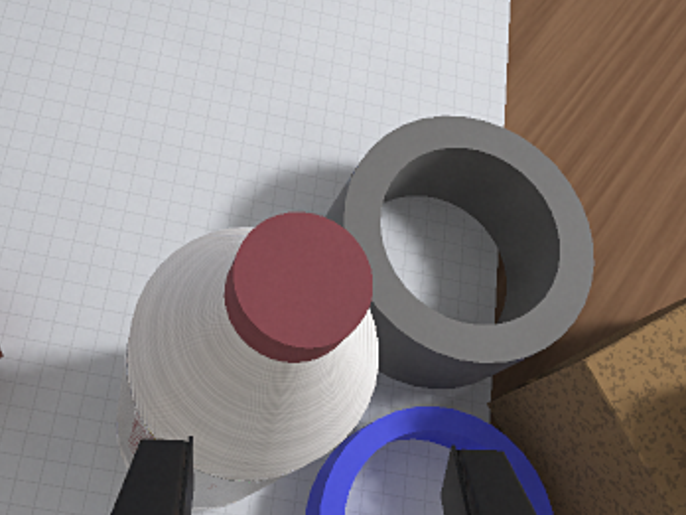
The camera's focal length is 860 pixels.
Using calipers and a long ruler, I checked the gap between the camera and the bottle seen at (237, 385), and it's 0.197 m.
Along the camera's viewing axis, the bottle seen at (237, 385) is 0.197 m out.
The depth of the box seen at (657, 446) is 0.301 m.
